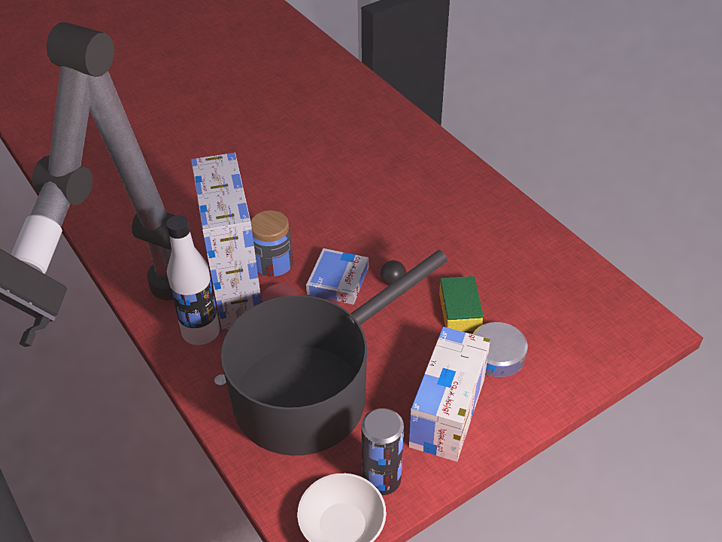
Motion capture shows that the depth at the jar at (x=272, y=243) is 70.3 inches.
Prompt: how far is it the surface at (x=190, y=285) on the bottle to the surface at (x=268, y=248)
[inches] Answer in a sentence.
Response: From the surface at (x=190, y=285) on the bottle to the surface at (x=268, y=248) it is 9.1 inches.

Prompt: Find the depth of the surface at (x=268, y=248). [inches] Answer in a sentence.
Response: The surface at (x=268, y=248) is at a depth of 70.5 inches.

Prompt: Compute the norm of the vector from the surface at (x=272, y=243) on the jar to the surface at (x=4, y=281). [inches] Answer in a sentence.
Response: Between the surface at (x=272, y=243) on the jar and the surface at (x=4, y=281), the distance is 21.9 inches.

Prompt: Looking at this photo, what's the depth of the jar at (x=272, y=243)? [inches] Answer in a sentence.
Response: Measured from the camera, the jar at (x=272, y=243) is 70.3 inches away.

